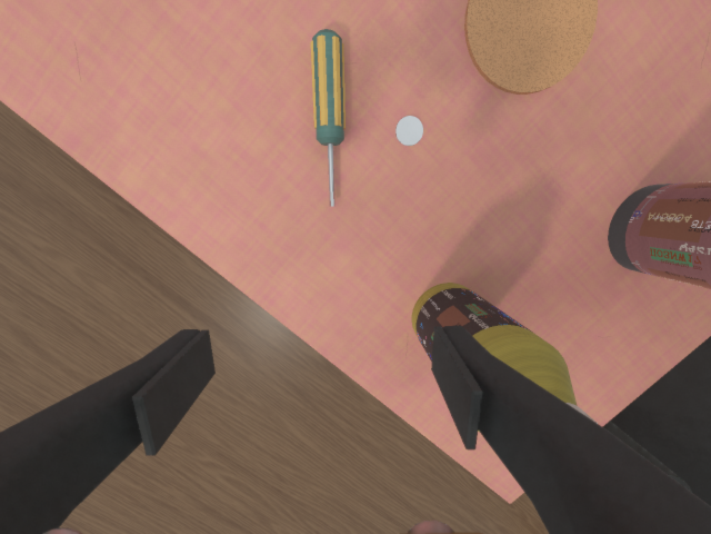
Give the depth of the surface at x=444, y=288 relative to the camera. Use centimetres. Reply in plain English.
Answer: The depth is 22.7 centimetres.
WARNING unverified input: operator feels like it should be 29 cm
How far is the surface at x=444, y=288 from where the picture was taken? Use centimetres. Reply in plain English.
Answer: I'd estimate 22.7 centimetres.
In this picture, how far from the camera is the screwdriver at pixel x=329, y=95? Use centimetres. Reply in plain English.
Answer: It's 18.7 centimetres away.
